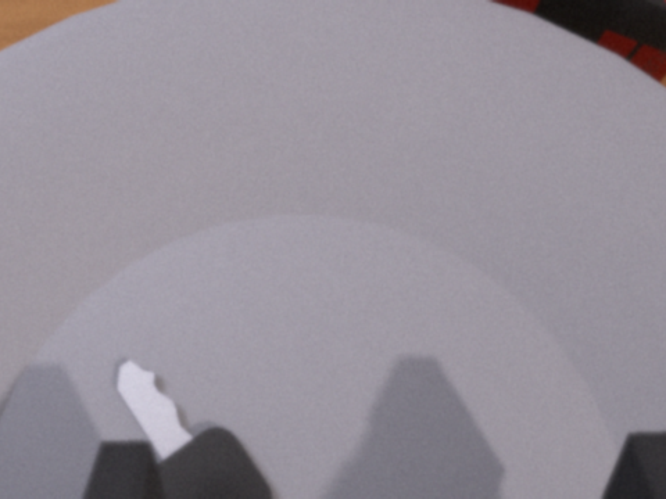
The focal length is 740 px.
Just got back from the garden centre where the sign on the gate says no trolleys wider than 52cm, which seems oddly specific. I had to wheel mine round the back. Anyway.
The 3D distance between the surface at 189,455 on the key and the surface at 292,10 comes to 8.4cm.
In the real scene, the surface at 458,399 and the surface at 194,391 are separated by 4.8cm, point to point.
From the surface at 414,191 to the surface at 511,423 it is 4.6cm.
